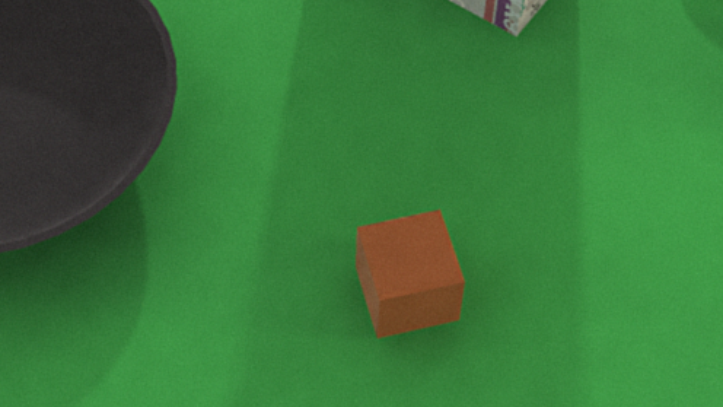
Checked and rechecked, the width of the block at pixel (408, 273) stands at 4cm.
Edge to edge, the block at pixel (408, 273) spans 4cm.
